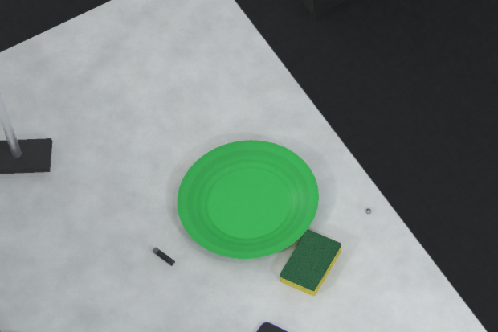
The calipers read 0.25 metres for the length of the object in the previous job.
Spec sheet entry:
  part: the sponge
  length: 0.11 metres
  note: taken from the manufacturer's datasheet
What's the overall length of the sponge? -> 0.11 metres
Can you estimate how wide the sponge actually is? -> 0.07 metres
